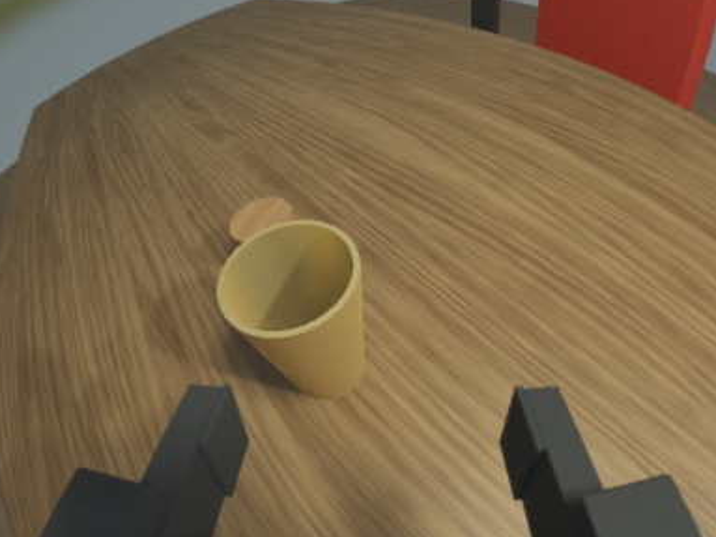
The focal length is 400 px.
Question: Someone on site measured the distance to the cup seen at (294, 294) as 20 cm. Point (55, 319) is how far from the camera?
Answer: Approximately 27 cm.

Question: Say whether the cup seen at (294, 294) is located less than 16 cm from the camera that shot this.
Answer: No.

